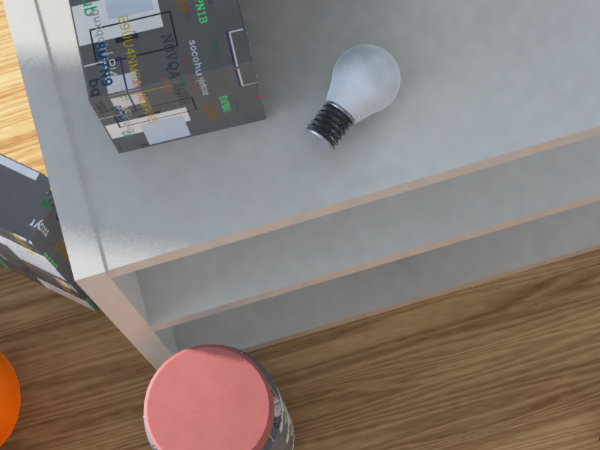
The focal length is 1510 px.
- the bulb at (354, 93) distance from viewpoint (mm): 675
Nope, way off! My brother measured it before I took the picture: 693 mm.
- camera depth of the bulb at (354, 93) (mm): 693
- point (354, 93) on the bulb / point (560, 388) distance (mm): 351
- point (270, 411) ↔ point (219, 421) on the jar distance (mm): 28
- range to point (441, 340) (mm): 980
